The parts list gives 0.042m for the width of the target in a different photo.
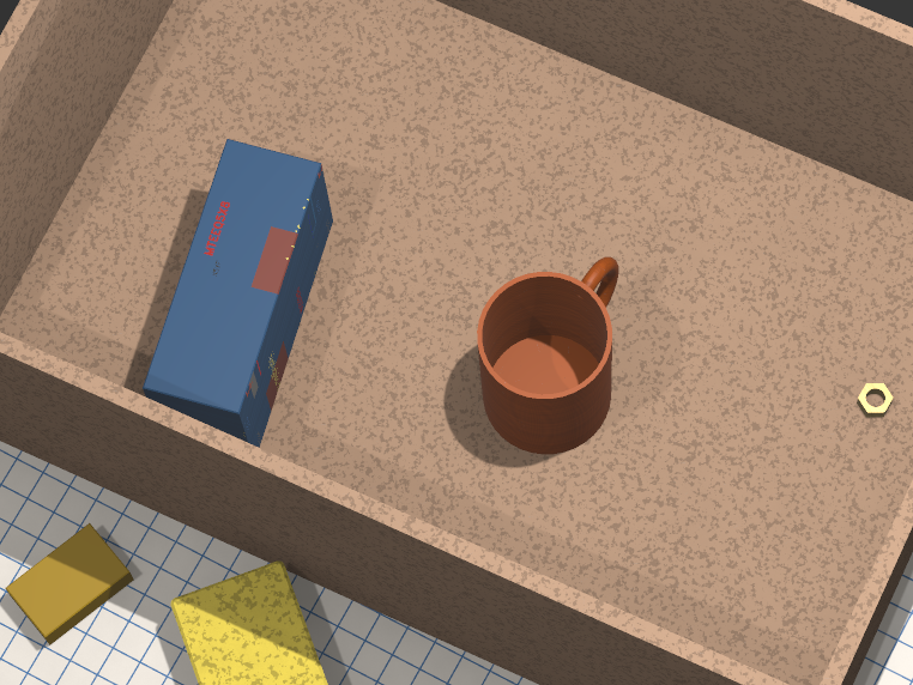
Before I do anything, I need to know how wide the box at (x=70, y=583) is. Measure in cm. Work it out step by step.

Distance from the camera: about 201.3 cm
Endpoints: (48, 556), (91, 611)
Span in pixels = sqrt((91 - 48)^2 + (611 - 556)^2) = 70 px
Focal length: about 3260 px
Actual span = distance from the camera * span in pixels / focal length = 201.3 * 70 / 3260 = 4.3 cm
